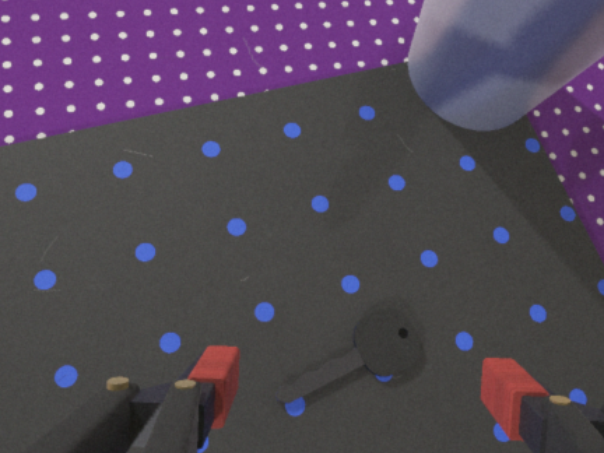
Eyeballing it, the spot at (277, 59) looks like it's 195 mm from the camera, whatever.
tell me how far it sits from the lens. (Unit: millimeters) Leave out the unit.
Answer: 257
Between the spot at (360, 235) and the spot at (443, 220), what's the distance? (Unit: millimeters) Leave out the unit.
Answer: 37
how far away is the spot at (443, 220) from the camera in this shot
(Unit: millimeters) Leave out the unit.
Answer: 238
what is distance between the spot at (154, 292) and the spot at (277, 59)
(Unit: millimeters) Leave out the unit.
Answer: 116
